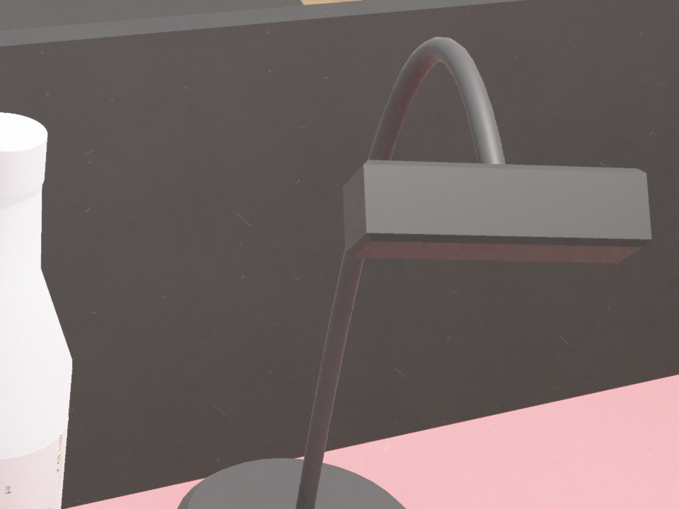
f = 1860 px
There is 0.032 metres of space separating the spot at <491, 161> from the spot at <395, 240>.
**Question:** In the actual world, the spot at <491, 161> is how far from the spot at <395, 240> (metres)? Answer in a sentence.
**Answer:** It comes to 0.032 metres.

